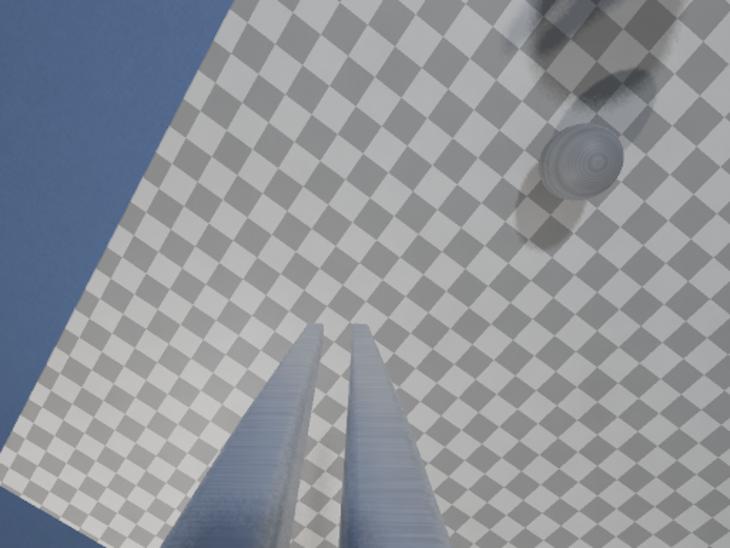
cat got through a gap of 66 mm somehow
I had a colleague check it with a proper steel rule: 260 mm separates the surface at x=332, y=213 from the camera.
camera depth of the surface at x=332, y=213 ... 260 mm
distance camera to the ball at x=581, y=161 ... 201 mm
